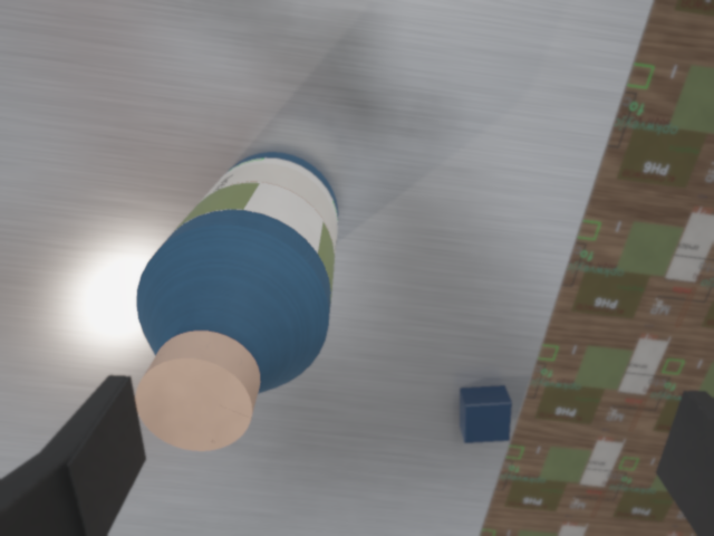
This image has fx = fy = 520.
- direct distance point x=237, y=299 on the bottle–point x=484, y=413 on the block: 209 mm
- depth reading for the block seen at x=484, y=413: 312 mm
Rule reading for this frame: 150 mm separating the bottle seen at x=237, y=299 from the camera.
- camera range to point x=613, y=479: 1394 mm
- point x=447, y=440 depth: 338 mm
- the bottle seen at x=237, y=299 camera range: 150 mm
